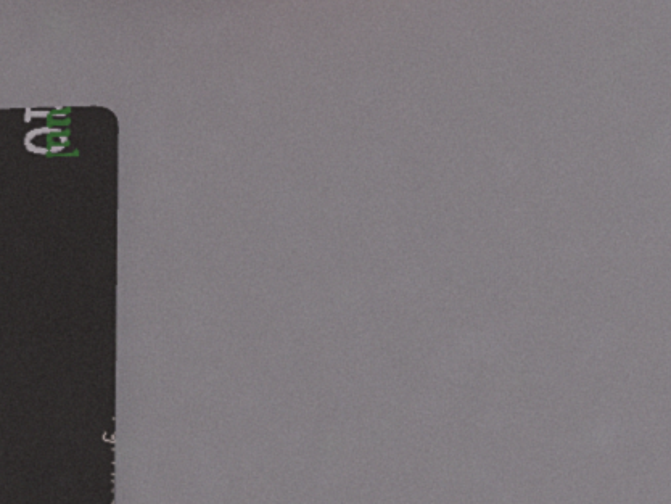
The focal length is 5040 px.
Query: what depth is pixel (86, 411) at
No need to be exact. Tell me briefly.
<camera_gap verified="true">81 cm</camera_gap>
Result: Pixel (86, 411) is at a depth of 81 cm.
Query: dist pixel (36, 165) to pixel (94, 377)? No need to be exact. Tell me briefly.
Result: Taking depth into account, pixel (36, 165) and pixel (94, 377) are 5 cm apart.
